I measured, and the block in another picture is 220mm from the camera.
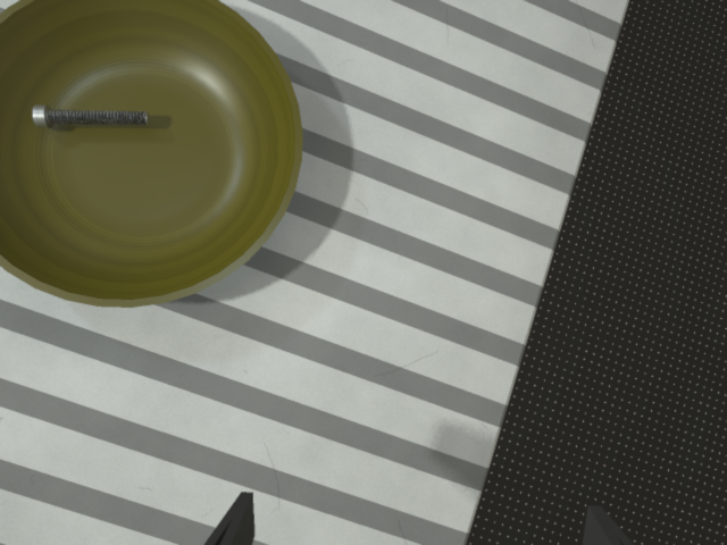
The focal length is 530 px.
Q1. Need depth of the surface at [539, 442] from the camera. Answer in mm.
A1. 1130mm

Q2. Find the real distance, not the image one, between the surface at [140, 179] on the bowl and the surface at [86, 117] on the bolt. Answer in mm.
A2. 32mm

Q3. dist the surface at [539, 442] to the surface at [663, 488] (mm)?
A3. 303mm

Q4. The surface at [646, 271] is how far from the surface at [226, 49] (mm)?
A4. 1212mm

